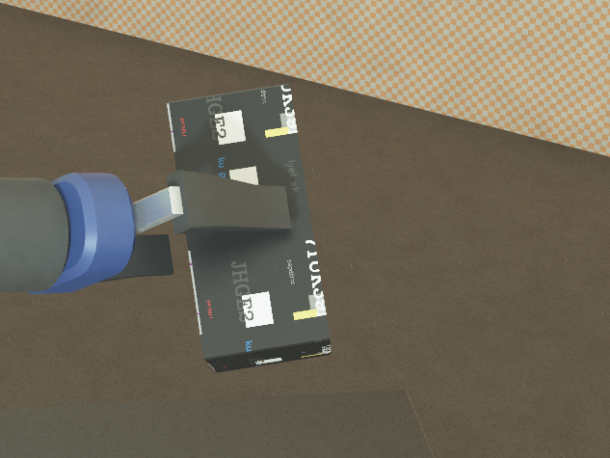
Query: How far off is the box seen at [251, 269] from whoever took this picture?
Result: About 77 cm.
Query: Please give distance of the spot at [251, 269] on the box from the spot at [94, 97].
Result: About 268.1 cm.
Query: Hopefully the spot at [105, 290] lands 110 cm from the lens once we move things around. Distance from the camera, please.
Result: About 267.7 cm.
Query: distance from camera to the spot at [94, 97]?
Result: About 340.1 cm.
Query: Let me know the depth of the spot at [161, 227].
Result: About 289.1 cm.
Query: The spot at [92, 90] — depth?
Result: About 343.7 cm.
